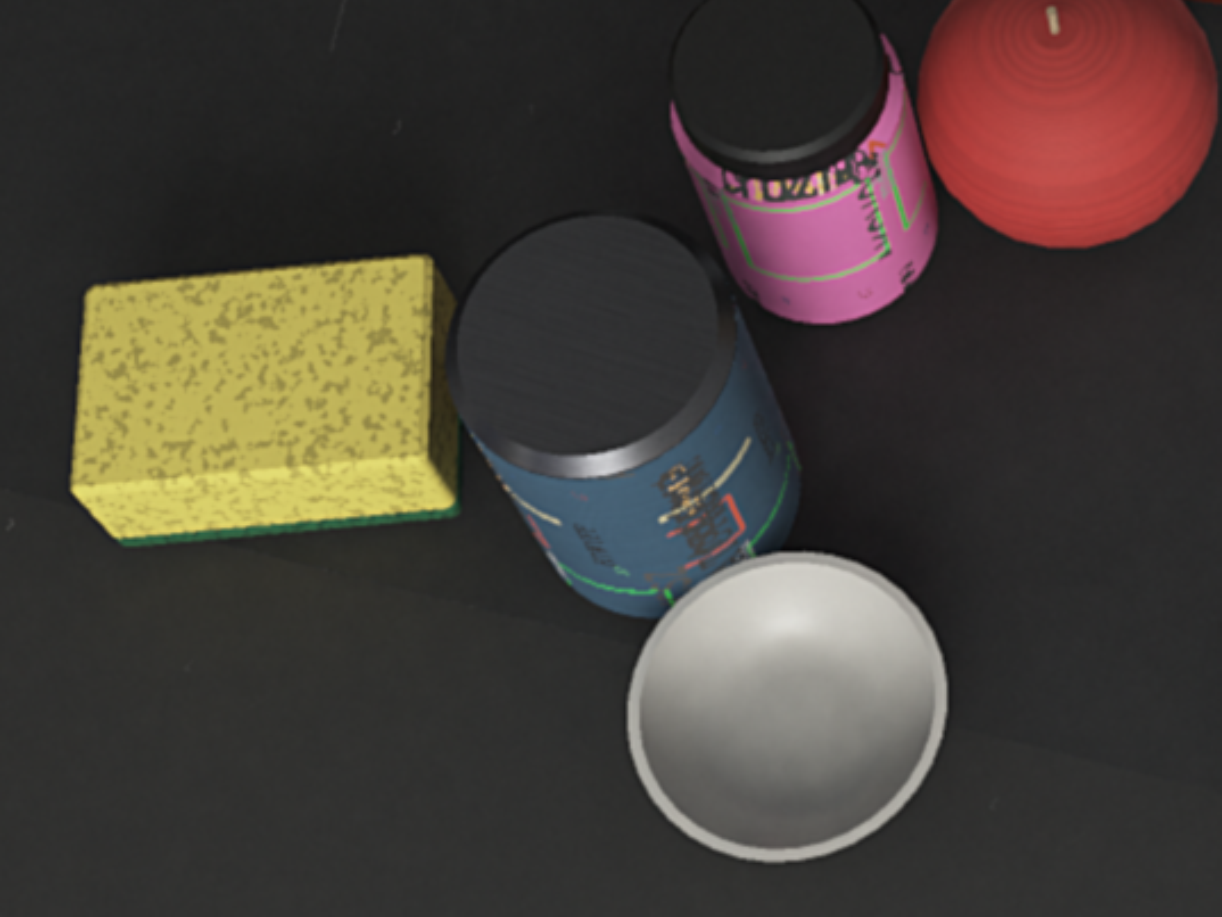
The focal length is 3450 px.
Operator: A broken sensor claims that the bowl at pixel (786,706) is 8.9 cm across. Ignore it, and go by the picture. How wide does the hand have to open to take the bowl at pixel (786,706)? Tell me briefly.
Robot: 8.3 cm, roughly.
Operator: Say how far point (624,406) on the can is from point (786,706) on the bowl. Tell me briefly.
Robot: The distance is about 11.7 cm.
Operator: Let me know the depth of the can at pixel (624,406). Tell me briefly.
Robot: The can at pixel (624,406) sits about 85.2 cm away.
